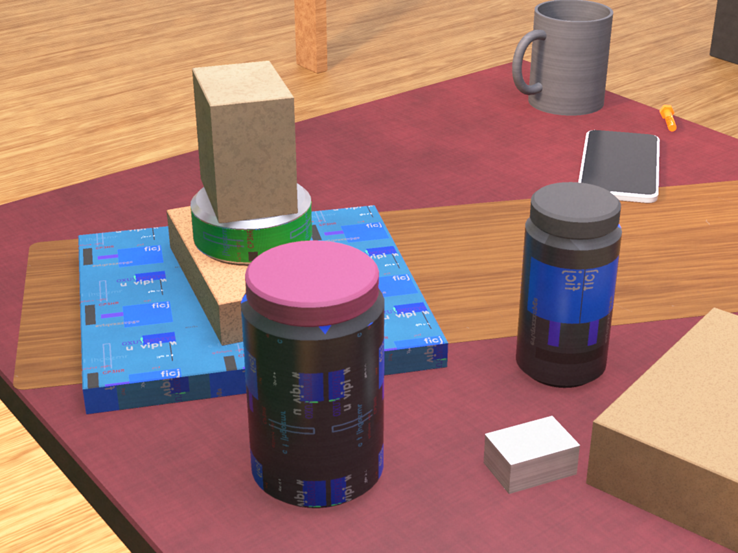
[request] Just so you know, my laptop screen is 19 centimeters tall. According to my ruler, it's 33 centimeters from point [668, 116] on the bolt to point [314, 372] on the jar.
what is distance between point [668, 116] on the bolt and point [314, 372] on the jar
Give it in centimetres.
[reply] 33 centimeters
